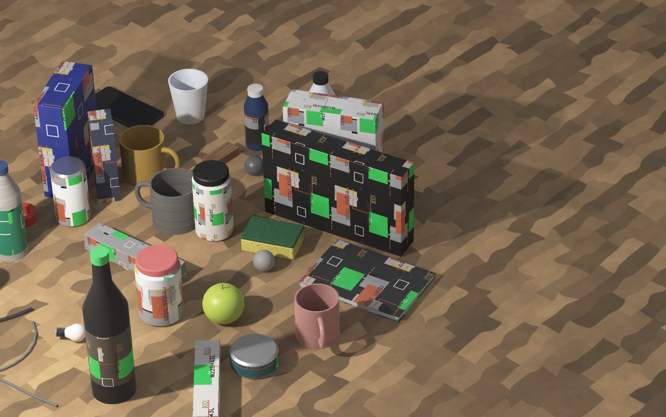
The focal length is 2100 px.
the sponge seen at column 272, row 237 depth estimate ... 12.6 feet
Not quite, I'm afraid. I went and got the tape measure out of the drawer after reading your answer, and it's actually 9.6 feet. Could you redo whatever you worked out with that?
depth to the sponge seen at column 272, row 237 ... 9.6 feet
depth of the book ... 9.4 feet
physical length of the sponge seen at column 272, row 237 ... 0.3 feet
